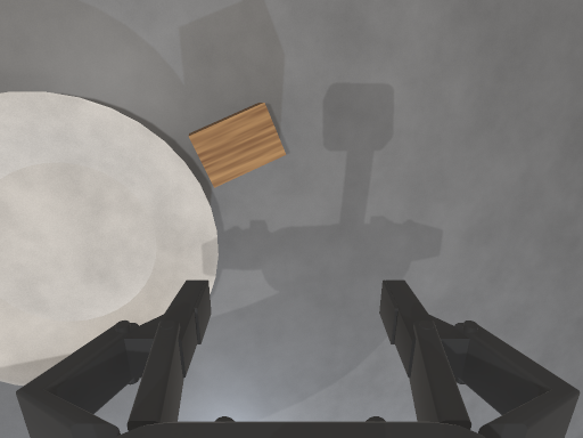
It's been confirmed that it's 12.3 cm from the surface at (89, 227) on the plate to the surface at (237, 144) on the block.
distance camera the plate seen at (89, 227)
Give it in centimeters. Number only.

27.4

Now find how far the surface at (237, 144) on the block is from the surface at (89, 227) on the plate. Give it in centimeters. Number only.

12.3

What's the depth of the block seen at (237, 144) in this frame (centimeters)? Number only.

26

